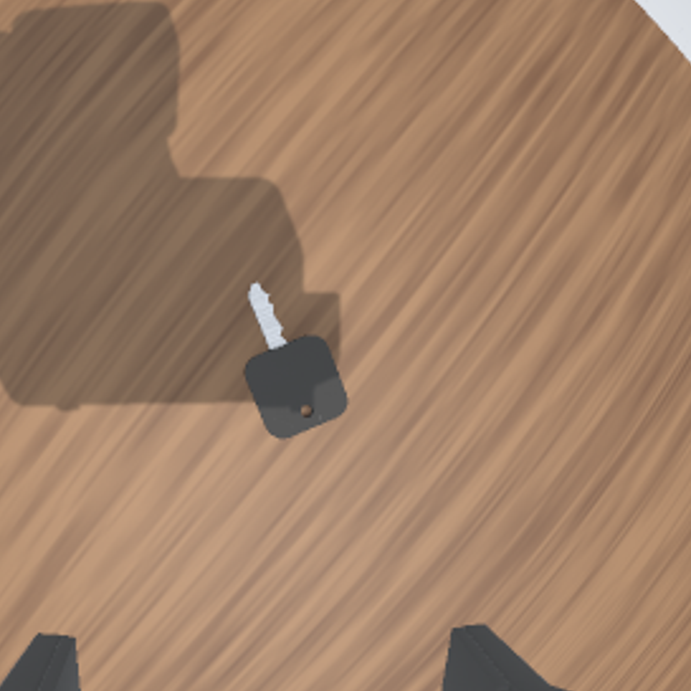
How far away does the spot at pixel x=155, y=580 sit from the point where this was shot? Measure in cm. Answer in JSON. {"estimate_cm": 18.7}
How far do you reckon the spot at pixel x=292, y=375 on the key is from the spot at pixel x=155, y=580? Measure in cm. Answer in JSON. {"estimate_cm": 8.1}
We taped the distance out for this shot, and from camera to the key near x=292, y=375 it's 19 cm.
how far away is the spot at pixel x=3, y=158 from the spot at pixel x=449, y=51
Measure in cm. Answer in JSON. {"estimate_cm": 15.3}
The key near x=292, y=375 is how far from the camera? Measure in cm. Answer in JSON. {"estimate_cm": 19}
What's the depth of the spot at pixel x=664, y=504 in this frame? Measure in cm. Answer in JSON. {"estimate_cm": 23.2}
